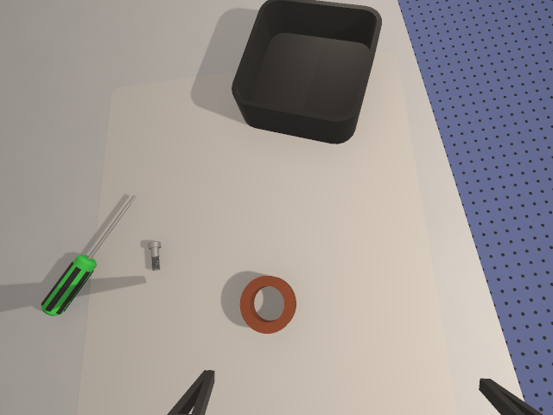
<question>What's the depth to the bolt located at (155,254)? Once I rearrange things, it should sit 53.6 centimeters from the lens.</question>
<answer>Around 32 centimeters.</answer>
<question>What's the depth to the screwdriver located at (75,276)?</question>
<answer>Around 31.5 centimeters.</answer>
